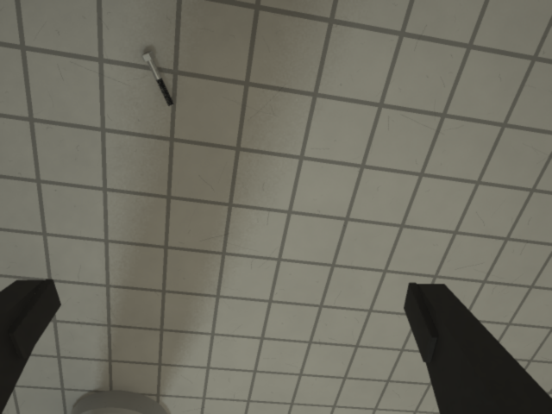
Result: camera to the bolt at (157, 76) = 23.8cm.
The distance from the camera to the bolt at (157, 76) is 23.8cm.
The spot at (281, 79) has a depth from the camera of 24.7cm.
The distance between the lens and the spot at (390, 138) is 26.9cm.
